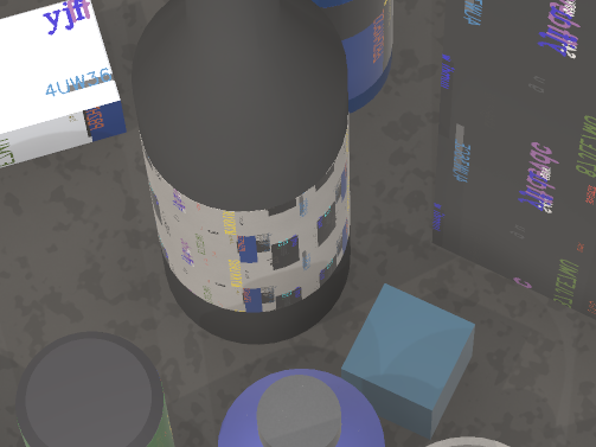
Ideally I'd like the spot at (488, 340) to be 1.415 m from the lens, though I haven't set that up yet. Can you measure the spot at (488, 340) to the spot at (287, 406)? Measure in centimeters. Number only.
17
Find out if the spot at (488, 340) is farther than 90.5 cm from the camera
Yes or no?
Yes
